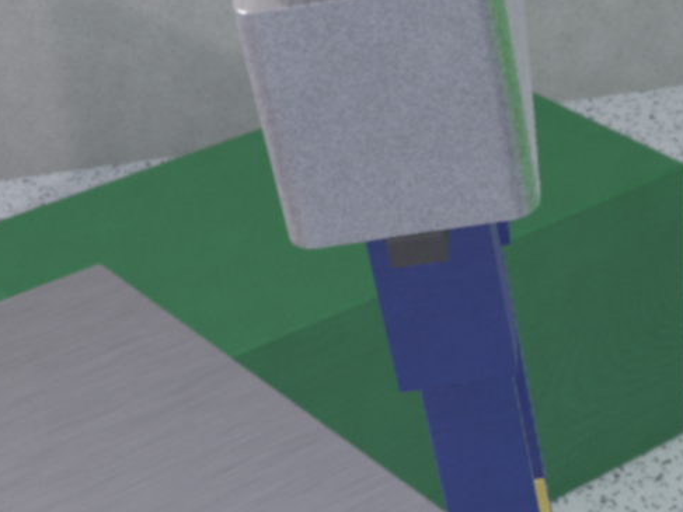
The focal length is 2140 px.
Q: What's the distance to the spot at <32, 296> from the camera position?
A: About 1210 mm.
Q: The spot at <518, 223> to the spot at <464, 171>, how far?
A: About 2088 mm.
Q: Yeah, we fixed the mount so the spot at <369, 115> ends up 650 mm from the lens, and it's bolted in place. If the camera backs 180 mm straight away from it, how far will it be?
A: 830 mm.
